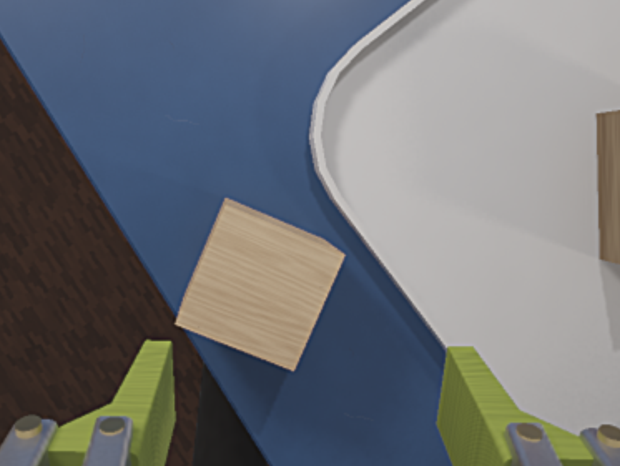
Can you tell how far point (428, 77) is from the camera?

Looks like 330 mm.

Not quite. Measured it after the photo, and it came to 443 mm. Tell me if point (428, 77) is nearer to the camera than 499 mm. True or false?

True

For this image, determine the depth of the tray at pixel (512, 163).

That's 459 mm.

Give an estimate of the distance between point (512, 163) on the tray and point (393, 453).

I get 241 mm.

